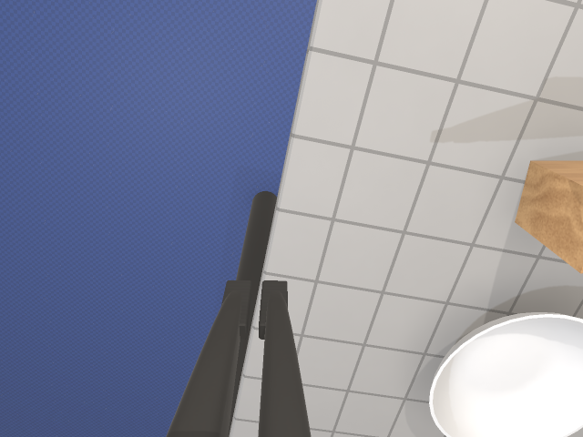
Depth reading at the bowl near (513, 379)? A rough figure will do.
~37 cm
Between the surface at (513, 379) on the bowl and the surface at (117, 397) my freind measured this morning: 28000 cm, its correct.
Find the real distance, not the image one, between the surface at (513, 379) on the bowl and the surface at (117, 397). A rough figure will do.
I think there's been a mix-up: it looks like 171 cm, not 28000 cm.
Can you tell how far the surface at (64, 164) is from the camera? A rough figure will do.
~125 cm
